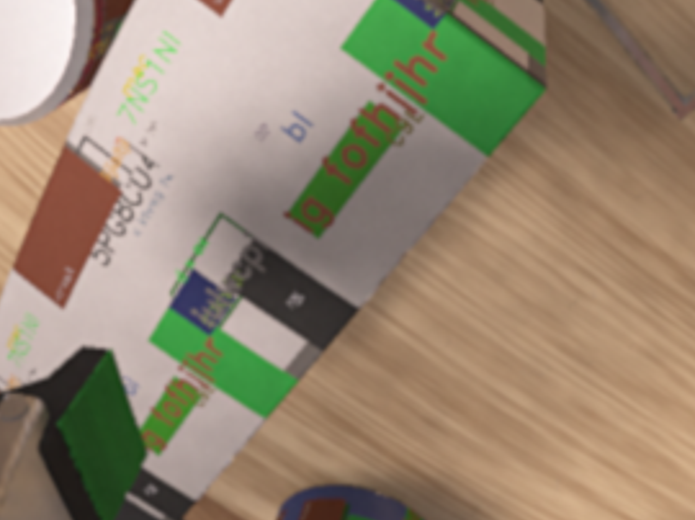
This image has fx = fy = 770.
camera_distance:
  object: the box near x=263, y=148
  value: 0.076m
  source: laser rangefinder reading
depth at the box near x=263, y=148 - 0.076m
